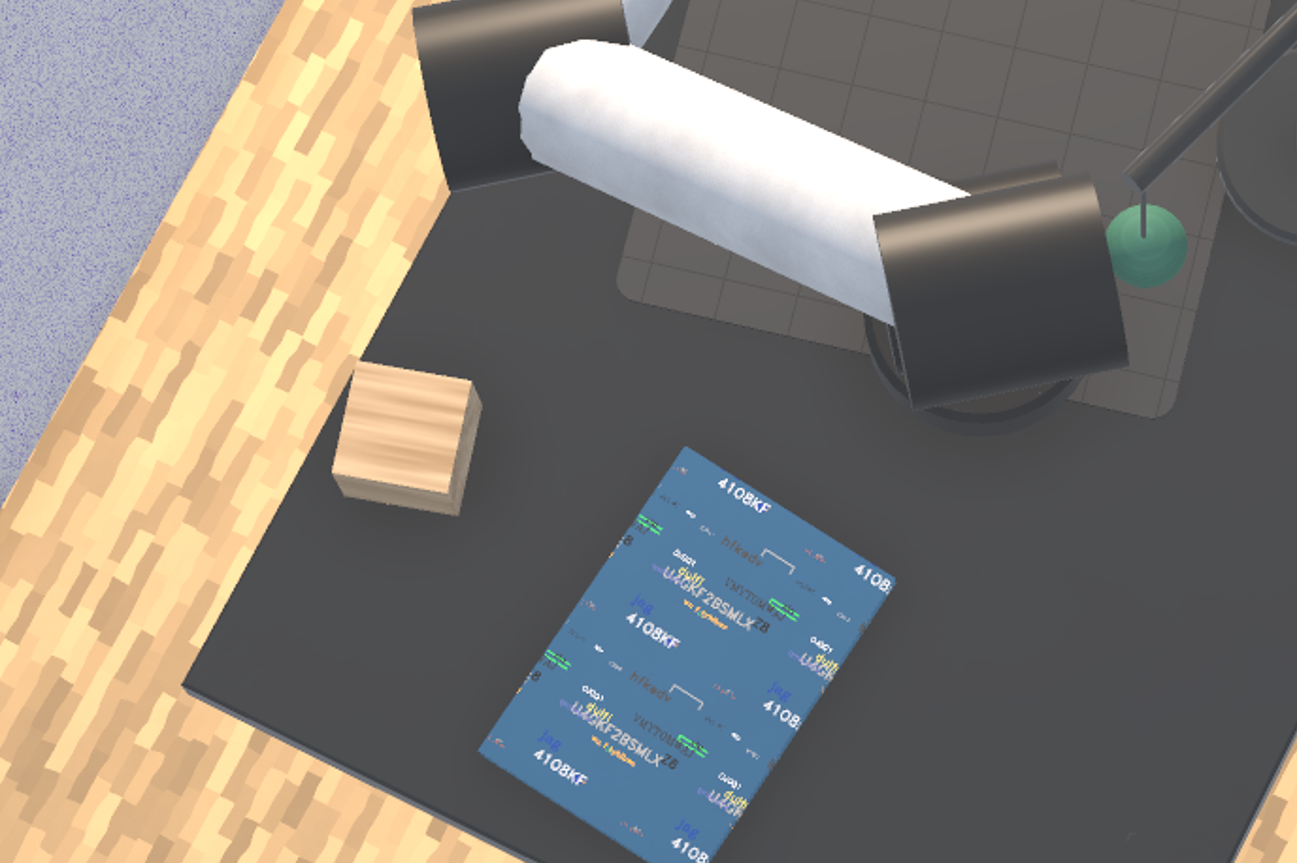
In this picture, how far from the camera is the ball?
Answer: 9.7 feet
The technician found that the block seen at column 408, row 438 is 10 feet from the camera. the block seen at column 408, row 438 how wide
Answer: 0.2 feet
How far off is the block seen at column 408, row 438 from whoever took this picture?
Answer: 10 feet
